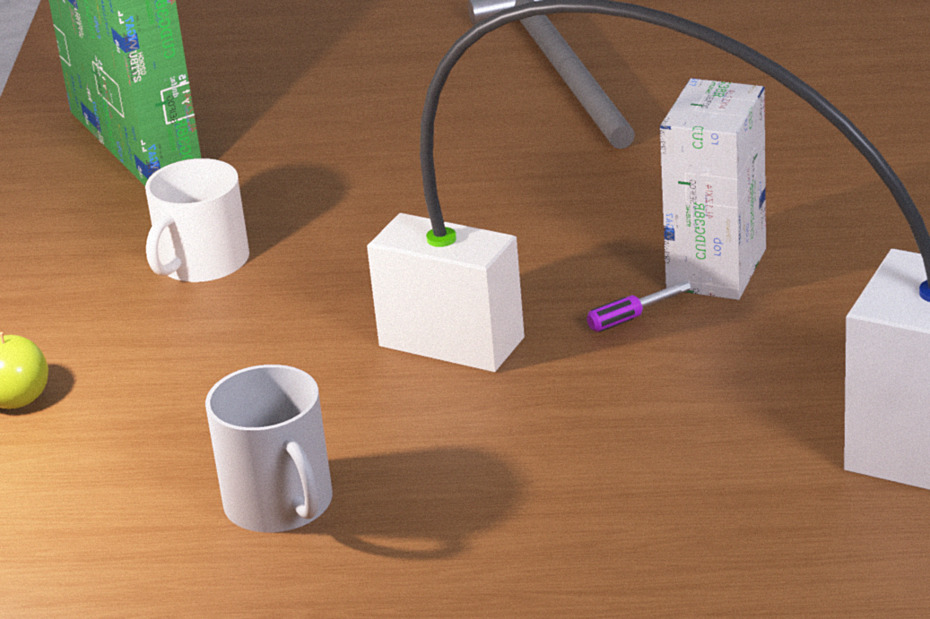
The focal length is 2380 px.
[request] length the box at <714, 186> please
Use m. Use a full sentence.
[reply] The overall length of the box at <714, 186> works out to 0.18 m.
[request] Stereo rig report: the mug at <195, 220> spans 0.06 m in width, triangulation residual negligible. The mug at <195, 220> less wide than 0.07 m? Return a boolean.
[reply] True
